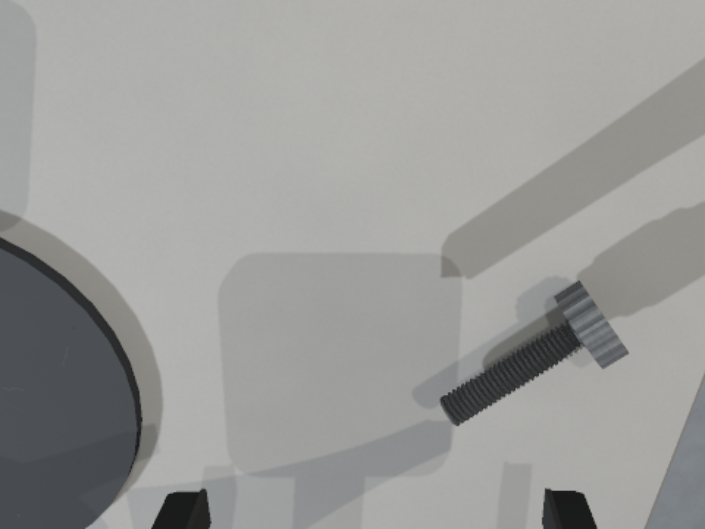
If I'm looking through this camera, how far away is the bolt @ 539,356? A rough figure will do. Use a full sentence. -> The camera is separated from the bolt @ 539,356 by 6 inches.
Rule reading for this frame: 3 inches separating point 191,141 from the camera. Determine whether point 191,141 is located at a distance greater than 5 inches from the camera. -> Nope
